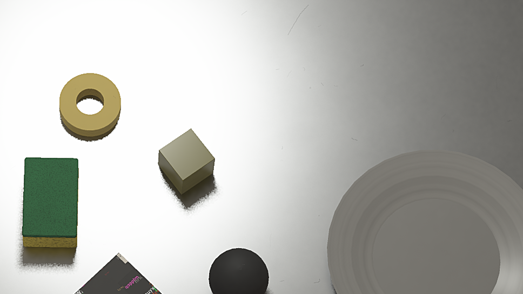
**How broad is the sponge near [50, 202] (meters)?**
Probably around 0.06 m.

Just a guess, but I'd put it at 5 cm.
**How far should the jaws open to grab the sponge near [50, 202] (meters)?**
Maybe 0.06 m.

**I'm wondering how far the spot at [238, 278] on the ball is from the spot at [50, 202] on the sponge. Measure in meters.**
About 0.23 m, straight-line.

